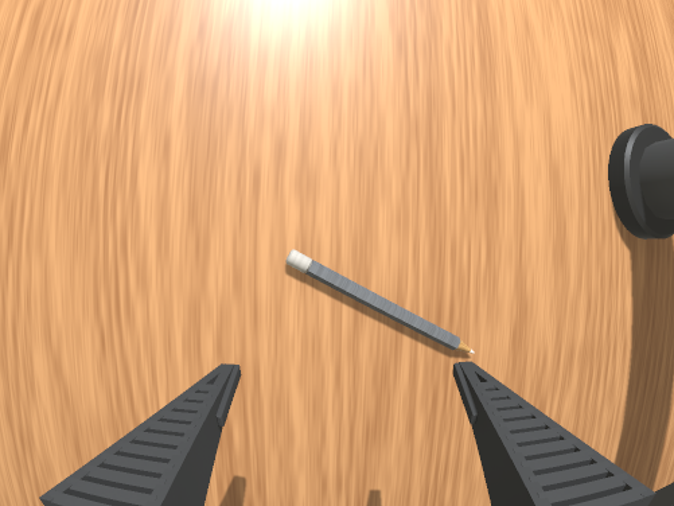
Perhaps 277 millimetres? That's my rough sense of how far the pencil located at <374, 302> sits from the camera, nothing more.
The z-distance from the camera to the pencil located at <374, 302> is 231 millimetres.
